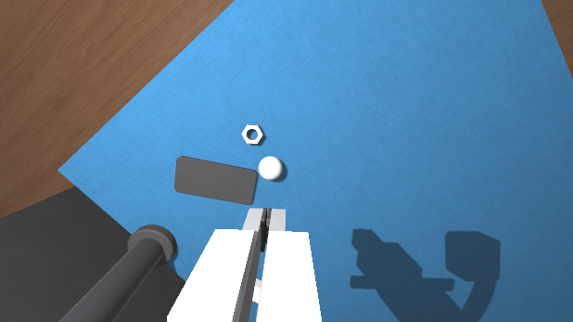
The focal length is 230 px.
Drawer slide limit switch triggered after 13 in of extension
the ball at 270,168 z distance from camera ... 15 in
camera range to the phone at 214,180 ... 17 in
